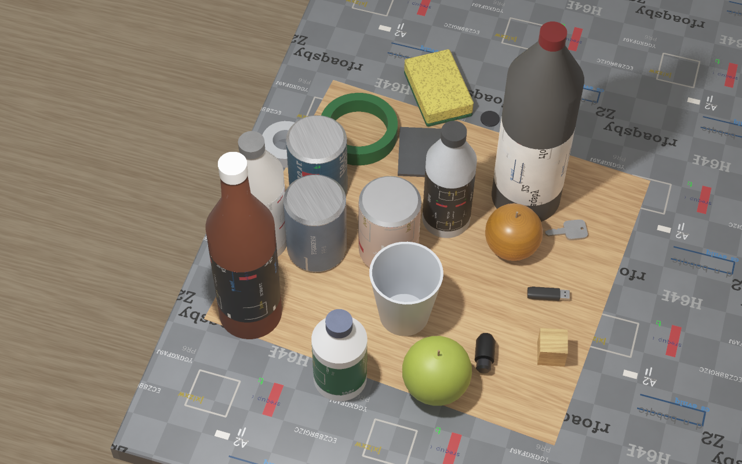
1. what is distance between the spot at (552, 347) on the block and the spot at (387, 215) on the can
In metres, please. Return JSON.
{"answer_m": 0.25}
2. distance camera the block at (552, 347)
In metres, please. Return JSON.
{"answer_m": 1.67}
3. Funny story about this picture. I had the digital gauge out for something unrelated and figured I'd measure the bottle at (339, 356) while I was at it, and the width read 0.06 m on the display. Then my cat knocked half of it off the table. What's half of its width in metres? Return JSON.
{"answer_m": 0.03}
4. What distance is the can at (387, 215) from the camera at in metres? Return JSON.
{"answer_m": 1.68}
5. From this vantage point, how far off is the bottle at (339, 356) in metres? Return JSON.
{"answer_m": 1.59}
